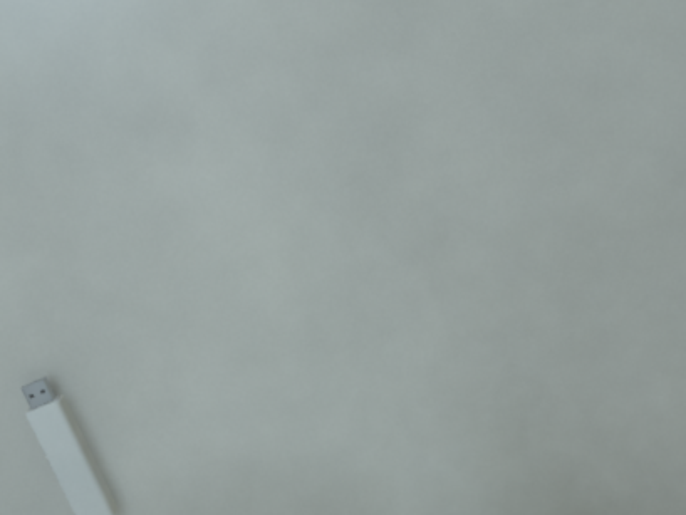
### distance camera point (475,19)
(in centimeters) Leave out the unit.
21.6

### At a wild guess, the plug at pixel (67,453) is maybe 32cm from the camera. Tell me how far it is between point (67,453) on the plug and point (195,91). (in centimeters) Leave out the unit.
11.1

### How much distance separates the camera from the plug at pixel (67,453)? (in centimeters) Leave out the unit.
22.4

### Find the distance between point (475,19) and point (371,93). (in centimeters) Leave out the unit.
3.5

